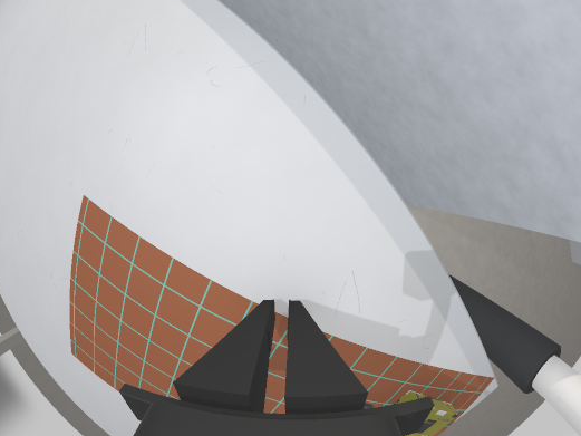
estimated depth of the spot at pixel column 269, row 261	0.161m
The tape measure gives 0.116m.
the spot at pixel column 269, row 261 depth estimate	0.116m
